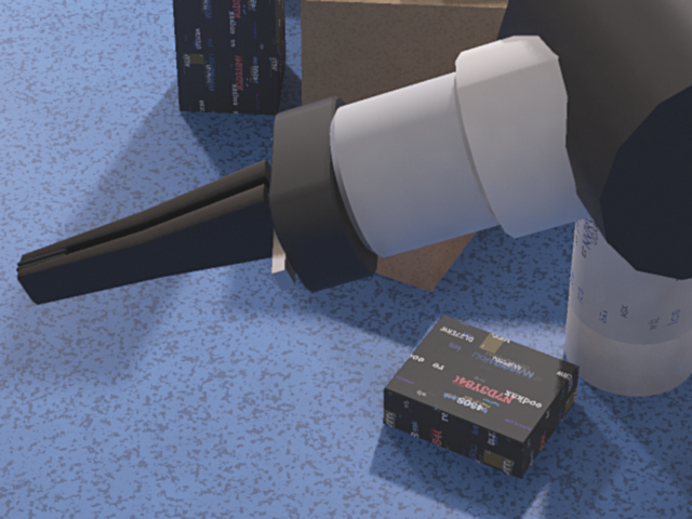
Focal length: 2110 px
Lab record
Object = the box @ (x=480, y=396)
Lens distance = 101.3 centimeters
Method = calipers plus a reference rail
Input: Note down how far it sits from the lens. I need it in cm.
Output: 101.3 centimeters
